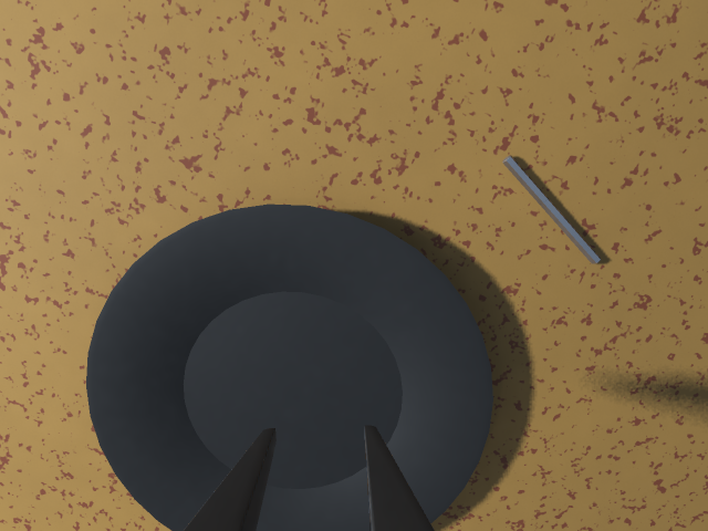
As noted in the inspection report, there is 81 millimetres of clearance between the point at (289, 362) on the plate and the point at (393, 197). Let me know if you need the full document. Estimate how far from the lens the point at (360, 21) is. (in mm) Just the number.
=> 138
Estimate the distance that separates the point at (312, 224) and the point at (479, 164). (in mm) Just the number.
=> 68
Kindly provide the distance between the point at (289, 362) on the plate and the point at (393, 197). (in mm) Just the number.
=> 81
